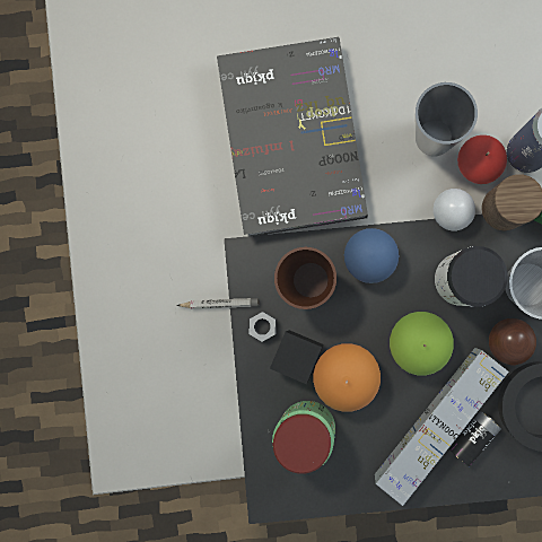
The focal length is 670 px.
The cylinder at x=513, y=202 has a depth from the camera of 76.9 centimeters.
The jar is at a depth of 74.3 centimeters.
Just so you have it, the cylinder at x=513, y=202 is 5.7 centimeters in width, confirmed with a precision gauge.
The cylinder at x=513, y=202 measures 5.7 centimeters across.
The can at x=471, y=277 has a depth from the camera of 77.8 centimeters.
